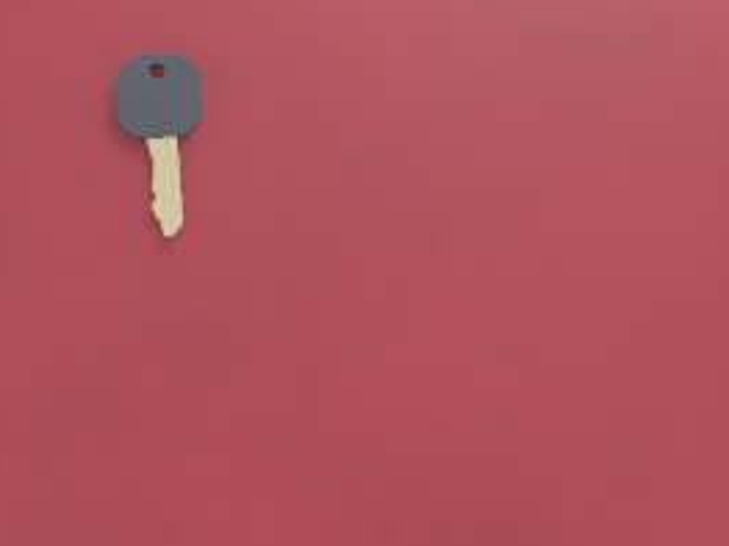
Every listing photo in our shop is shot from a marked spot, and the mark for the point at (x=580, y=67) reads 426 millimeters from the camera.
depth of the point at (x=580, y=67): 426 millimeters
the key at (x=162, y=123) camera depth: 404 millimeters
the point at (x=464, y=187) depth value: 415 millimeters
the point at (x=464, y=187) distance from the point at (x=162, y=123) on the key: 82 millimeters
